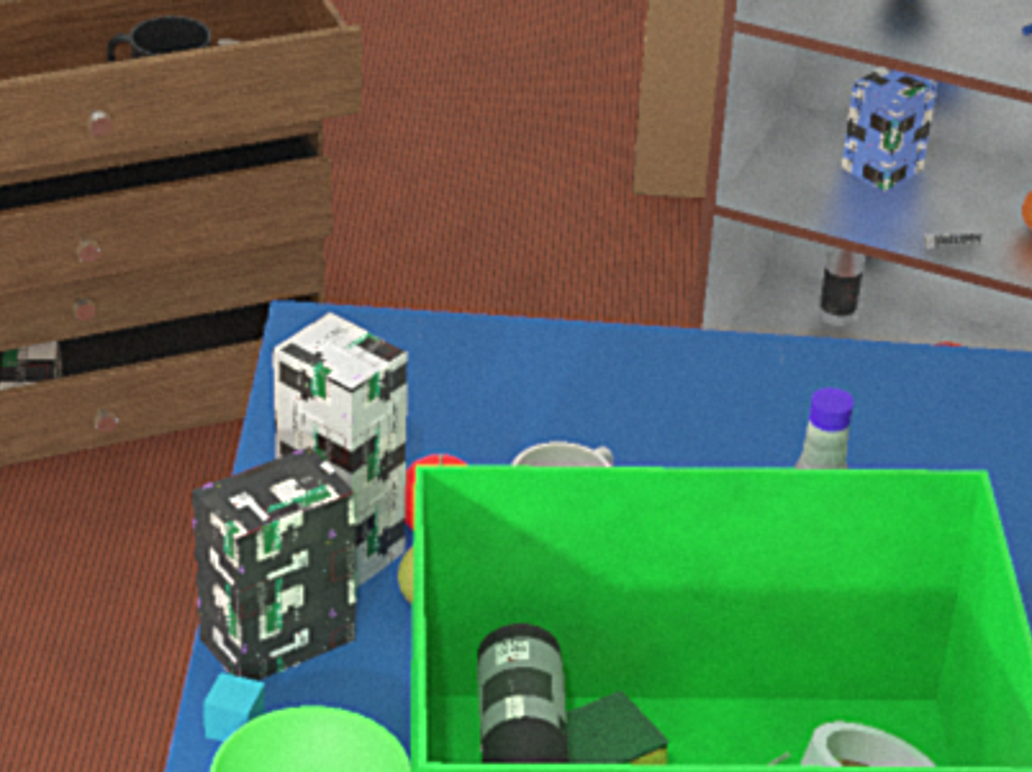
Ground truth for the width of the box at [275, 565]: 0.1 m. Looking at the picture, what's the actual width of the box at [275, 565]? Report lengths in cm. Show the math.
True span = 10.0 cm (from the question)
There's nothing to calculate: the width is 10.0 cm.
